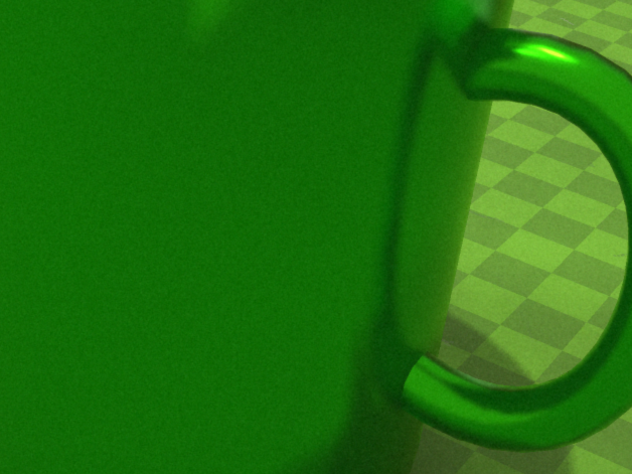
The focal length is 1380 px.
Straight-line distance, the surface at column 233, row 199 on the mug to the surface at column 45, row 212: 25 mm.
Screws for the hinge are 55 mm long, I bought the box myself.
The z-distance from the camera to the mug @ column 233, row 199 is 175 mm.
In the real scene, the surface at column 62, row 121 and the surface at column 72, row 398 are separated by 41 mm, point to point.
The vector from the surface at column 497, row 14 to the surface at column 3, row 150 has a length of 68 mm.
